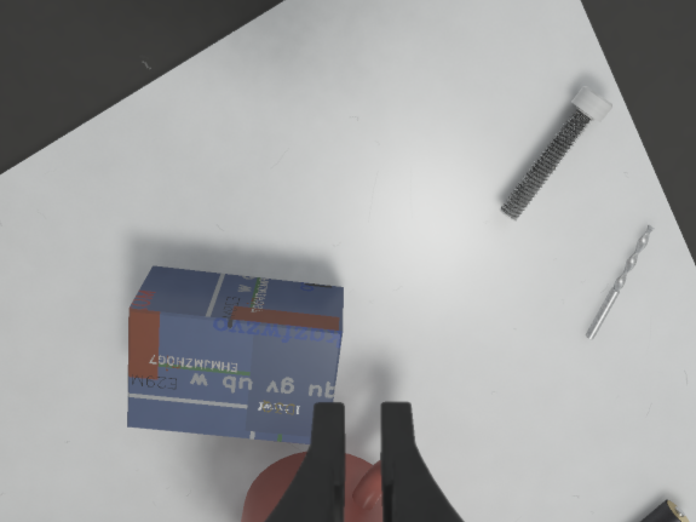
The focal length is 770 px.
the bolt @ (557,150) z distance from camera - 26.6cm
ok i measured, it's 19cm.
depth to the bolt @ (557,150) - 19cm
